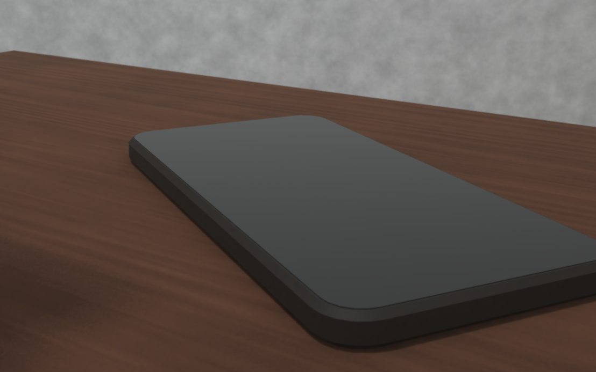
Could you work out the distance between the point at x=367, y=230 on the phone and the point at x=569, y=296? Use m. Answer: 0.047 m
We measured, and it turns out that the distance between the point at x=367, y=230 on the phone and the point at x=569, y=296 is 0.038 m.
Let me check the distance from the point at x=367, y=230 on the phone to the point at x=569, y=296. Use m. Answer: 0.038 m
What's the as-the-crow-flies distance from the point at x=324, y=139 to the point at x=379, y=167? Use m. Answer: 0.028 m
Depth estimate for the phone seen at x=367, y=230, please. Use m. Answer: 0.159 m
